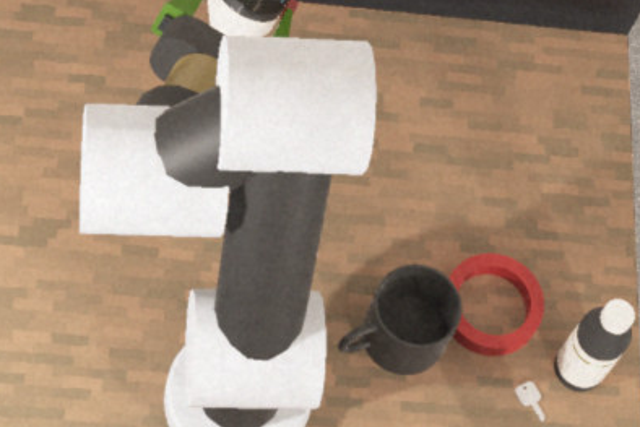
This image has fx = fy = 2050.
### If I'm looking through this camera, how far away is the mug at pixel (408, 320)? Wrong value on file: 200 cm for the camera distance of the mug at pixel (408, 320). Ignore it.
approximately 209 cm

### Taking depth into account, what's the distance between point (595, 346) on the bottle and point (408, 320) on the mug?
approximately 20 cm

